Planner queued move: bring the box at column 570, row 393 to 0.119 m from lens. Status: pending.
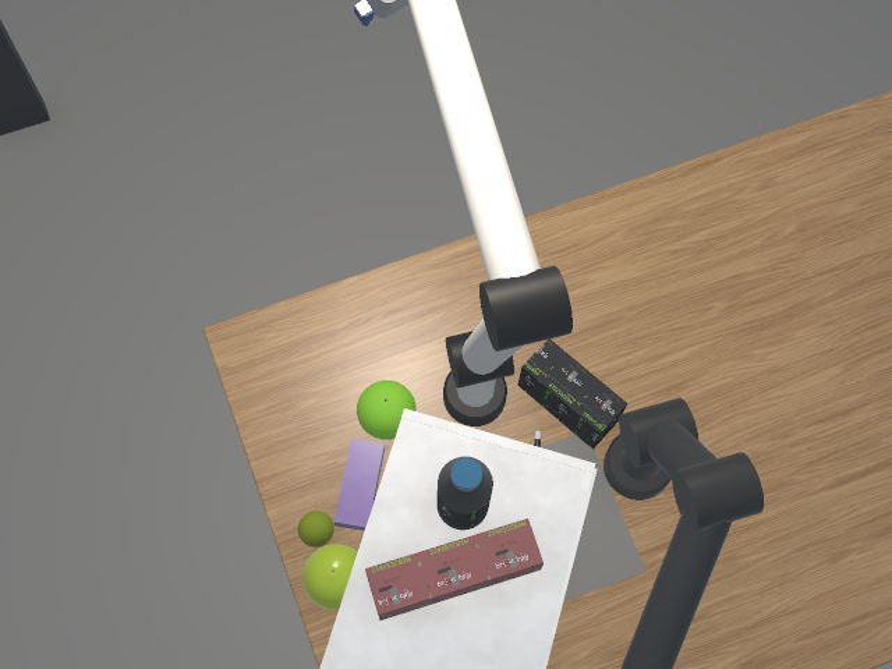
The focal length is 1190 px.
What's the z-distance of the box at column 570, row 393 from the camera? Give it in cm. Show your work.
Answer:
Actual size ≈ 14.2 cm
Edges: (530, 358), (611, 427)
Size in the image = √((611 - 530)² + (427 - 358)²) = 106 px
Distance from the camera = focal length · actual size / size in the image = 1190 · 14.2 / 106 = 159.4 cm
